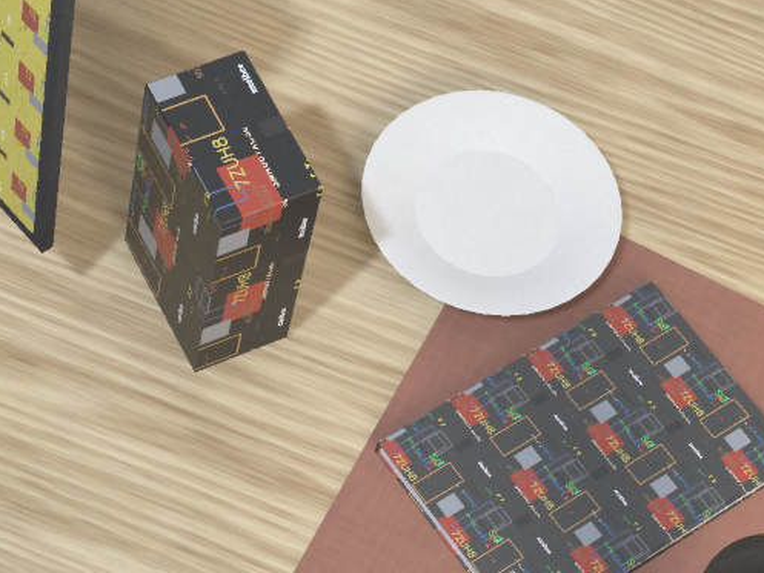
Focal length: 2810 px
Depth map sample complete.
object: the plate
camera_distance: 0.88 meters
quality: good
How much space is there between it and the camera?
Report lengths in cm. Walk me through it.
Distance ≈ 88.0 cm (from the question)
Answer: 88.0 cm
